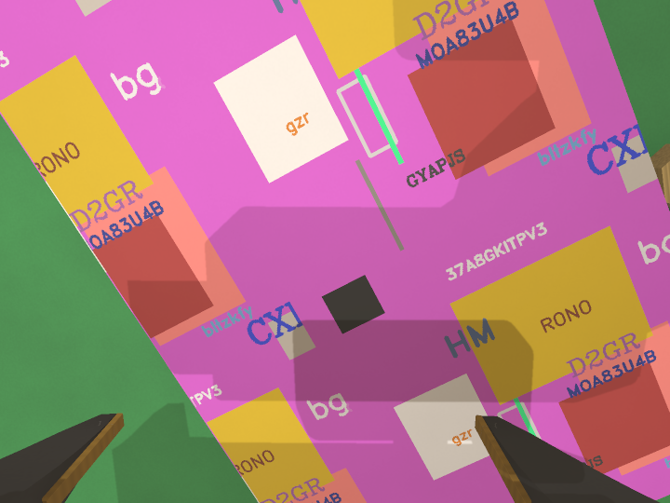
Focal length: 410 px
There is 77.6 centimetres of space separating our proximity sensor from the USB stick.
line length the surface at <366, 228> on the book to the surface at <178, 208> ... 6 centimetres
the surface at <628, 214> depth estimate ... 12.9 centimetres
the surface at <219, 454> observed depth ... 16.2 centimetres
